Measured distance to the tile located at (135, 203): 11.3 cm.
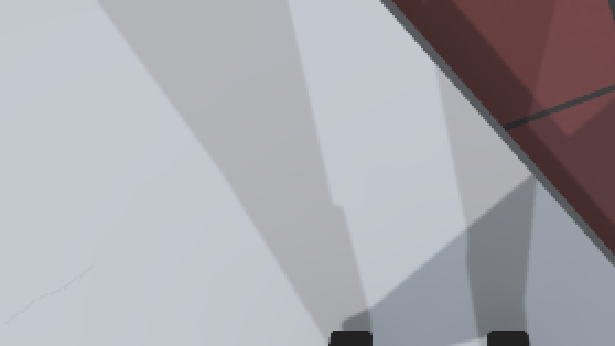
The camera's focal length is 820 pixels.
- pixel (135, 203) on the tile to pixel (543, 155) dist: 5.4 cm
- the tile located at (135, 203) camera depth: 11.3 cm
